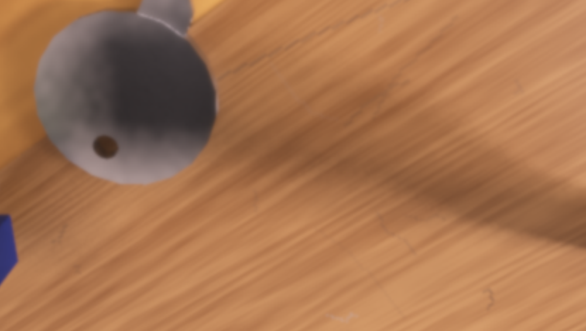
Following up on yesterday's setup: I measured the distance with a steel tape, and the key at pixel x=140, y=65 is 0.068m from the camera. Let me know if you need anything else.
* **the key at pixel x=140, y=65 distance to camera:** 0.068m
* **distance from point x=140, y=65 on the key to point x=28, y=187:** 0.024m
